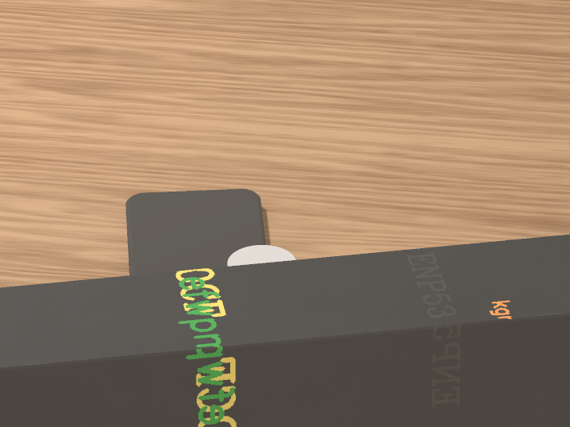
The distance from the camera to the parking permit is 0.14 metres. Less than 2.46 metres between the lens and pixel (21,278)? yes
